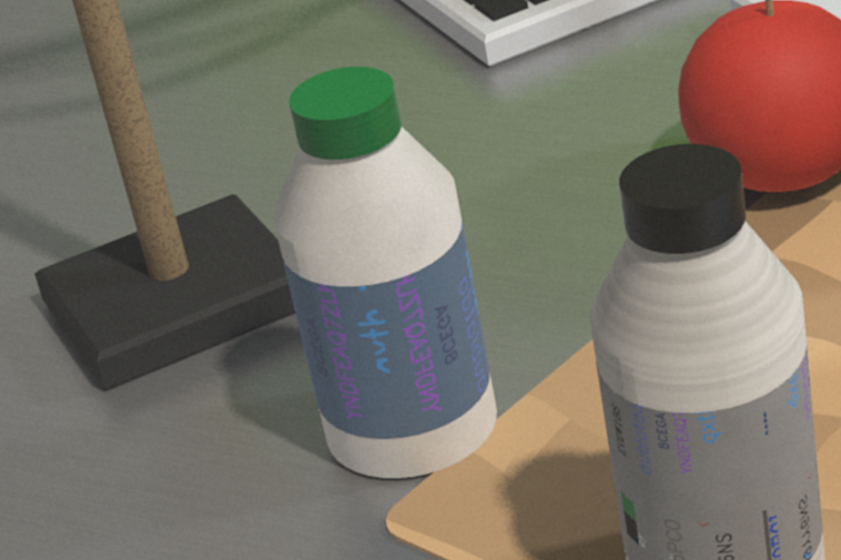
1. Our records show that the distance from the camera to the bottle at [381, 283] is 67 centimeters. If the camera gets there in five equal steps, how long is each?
13.4 centimeters.
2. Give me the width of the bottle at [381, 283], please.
About 5.5 centimeters.
